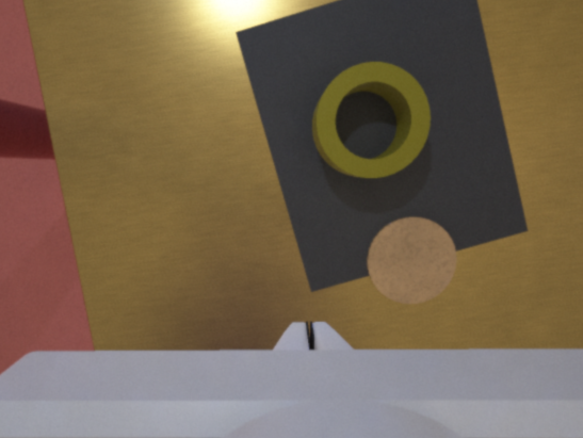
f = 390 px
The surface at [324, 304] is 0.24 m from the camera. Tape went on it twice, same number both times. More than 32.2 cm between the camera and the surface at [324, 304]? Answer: No
